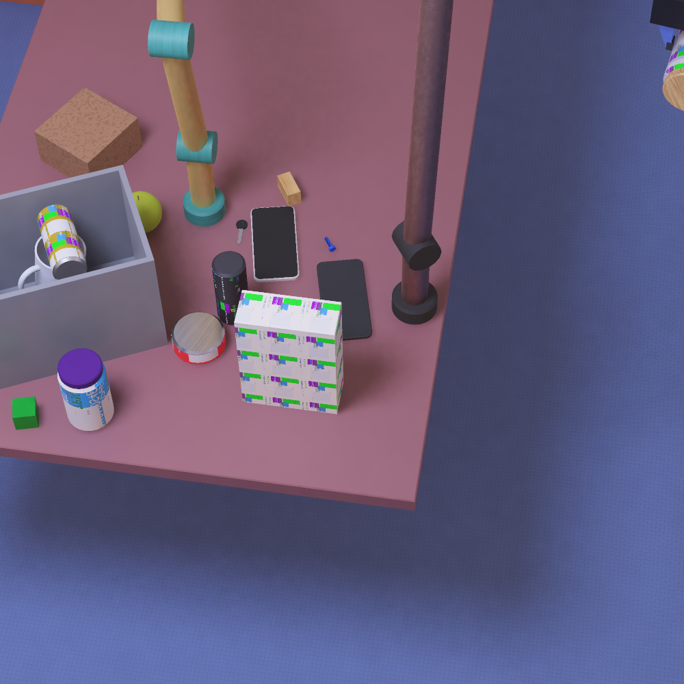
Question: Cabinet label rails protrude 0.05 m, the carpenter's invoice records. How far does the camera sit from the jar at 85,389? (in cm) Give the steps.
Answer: True size ≈ 7.1 cm
Endpoints: (62, 395), (108, 383)
Size in pixels = √((108 − 62)² + (395 − 383)²) = 48 px
Focal length ≈ 1750 px
Depth = focal length × true size ÷ size in pixels = 1750 × 7.1 ÷ 48 = 258.9 cm
